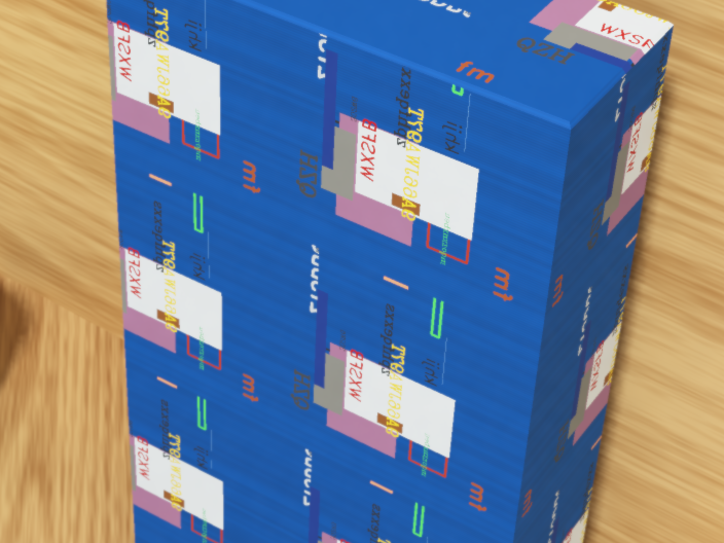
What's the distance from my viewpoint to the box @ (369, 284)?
34.5 cm

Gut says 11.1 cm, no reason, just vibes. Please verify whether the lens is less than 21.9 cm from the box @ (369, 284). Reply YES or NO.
NO

